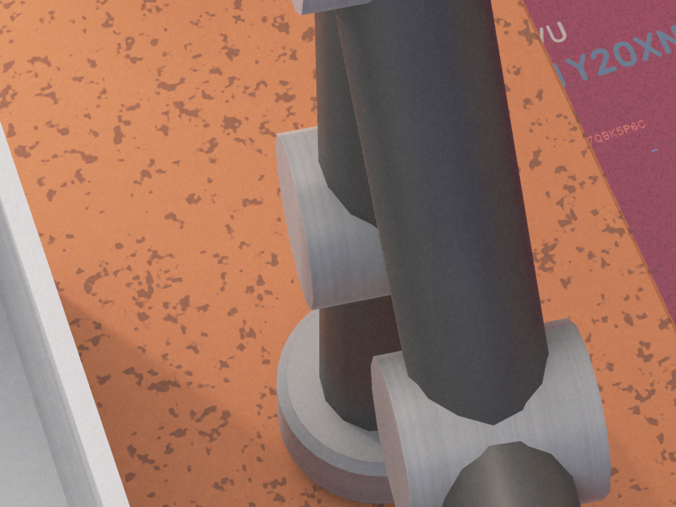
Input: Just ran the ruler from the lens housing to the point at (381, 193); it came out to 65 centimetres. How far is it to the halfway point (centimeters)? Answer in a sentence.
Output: That would be 32.5 centimetres.
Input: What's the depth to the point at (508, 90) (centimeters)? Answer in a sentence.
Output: The depth is 88.7 centimetres.
